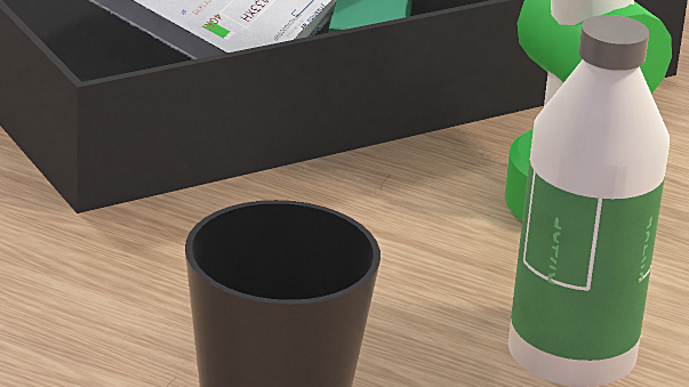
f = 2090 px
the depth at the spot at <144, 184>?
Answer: 1.115 meters
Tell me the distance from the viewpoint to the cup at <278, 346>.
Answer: 0.861 meters
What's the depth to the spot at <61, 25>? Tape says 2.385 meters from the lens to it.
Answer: 2.385 meters
